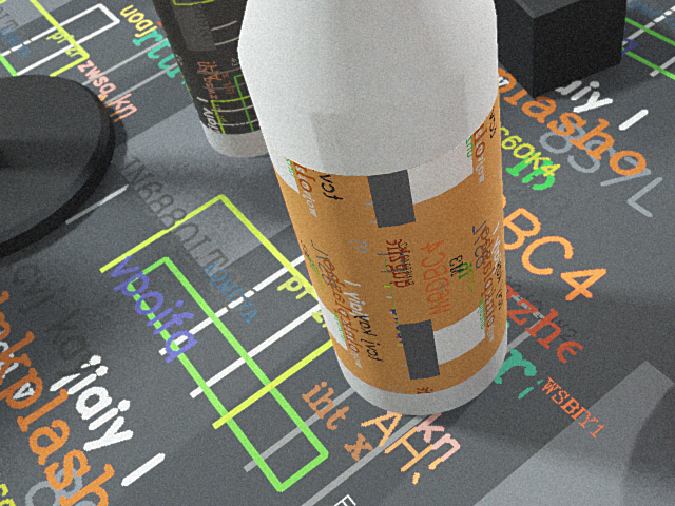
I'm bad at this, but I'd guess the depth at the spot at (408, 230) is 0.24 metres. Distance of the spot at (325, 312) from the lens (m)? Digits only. 0.272
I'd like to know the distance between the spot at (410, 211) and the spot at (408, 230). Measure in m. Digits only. 0.007
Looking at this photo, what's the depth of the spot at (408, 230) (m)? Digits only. 0.216
